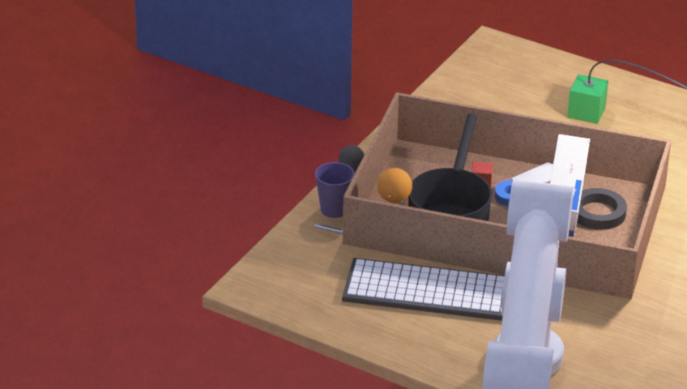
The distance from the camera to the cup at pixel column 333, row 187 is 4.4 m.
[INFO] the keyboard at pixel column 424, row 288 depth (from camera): 4.25 m
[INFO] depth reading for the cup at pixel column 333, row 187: 4.4 m
